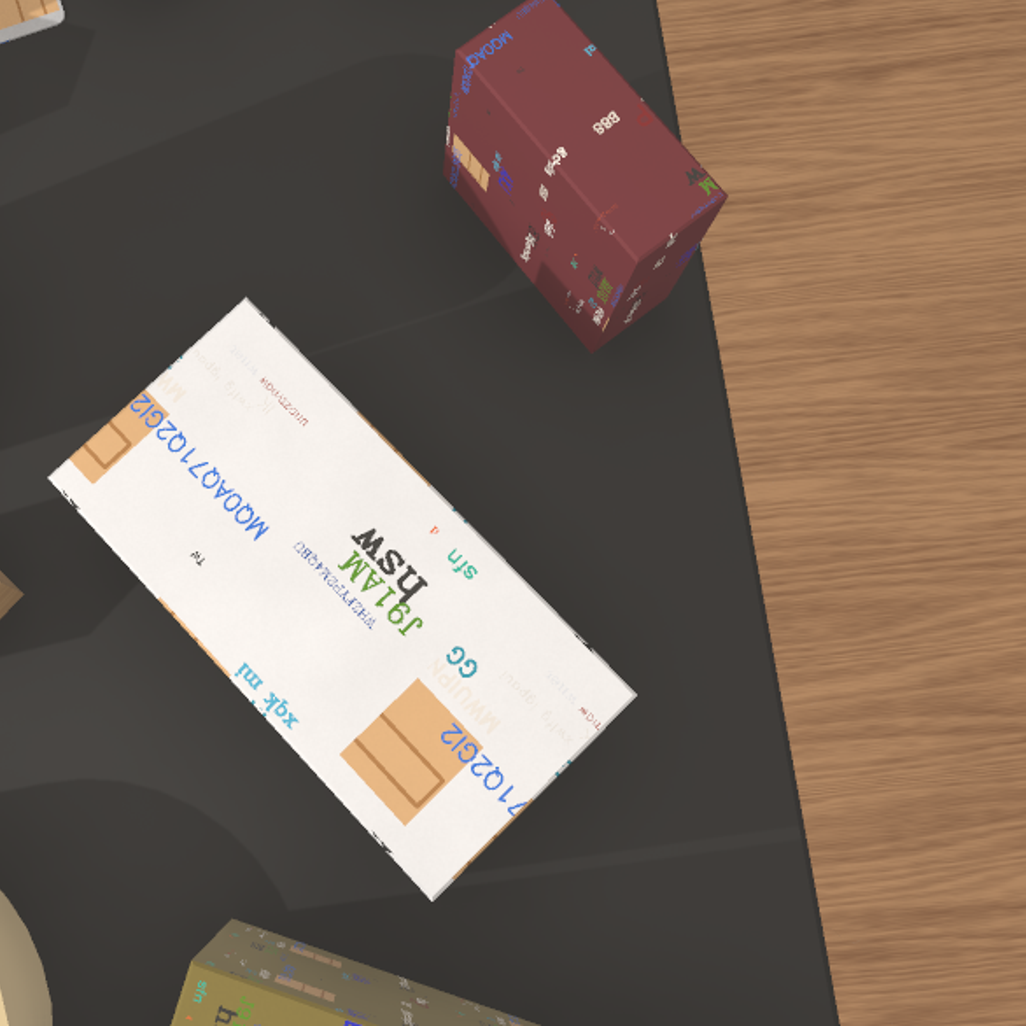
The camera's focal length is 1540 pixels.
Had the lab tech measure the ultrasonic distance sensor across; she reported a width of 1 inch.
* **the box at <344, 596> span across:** 2.6 inches
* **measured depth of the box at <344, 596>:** 14.5 inches
